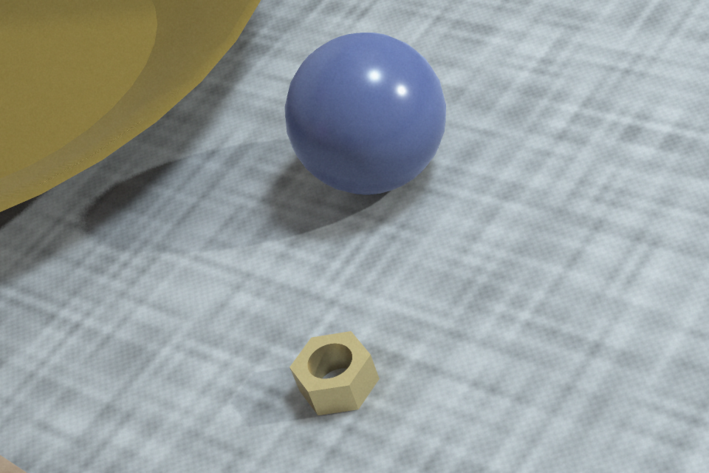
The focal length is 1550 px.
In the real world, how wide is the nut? 1.7 cm.
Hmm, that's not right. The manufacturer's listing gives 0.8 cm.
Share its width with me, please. 0.8 cm.
